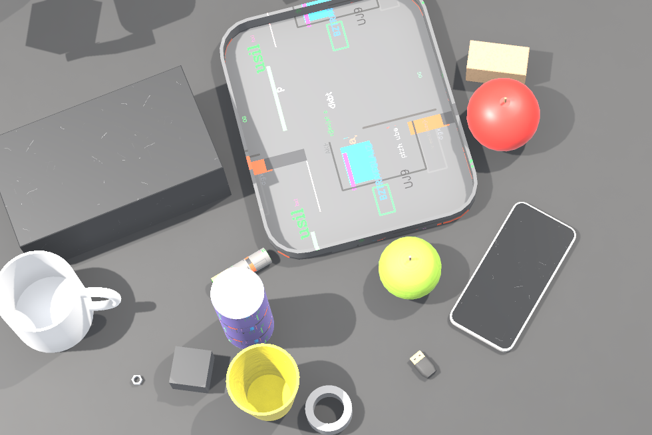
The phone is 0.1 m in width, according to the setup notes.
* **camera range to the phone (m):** 2.42
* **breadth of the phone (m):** 0.1
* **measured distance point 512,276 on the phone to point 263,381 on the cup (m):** 0.38
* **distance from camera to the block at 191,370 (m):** 2.35
